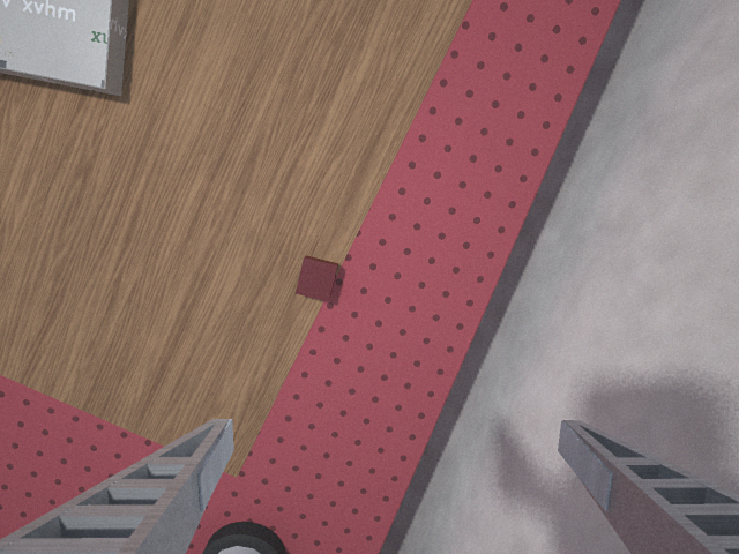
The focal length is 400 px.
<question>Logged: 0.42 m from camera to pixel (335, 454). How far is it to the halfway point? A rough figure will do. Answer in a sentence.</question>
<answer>That would be 0.21 m.</answer>
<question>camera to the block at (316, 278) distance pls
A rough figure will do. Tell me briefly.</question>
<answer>0.37 m.</answer>
